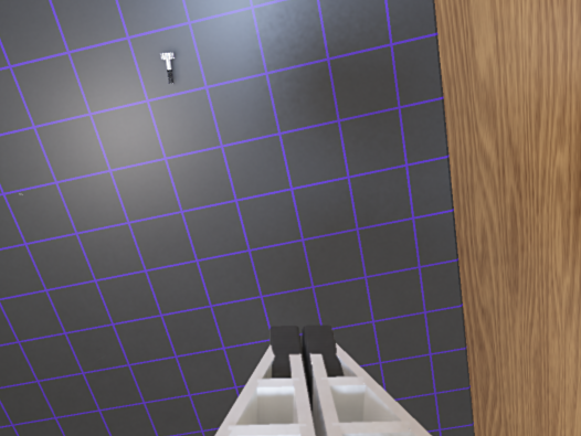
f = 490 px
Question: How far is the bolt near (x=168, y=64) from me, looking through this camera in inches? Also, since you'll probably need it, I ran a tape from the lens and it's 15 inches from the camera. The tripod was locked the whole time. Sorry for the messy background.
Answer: 15 inches

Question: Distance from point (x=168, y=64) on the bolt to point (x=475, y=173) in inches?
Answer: 38.7 inches

